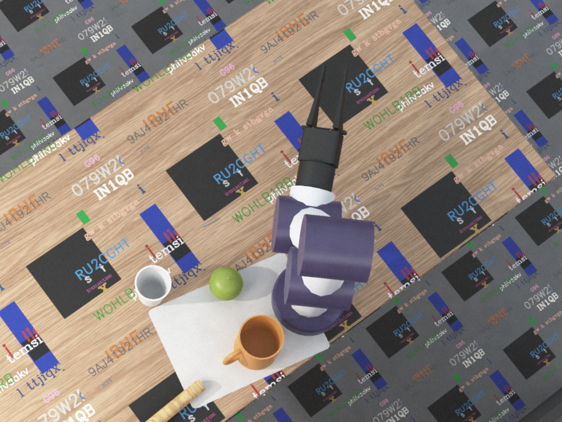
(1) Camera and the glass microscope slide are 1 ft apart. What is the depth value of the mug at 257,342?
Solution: roughly 10.5 ft
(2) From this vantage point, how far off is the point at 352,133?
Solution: roughly 11 ft
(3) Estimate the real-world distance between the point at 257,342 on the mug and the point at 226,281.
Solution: roughly 0.4 ft
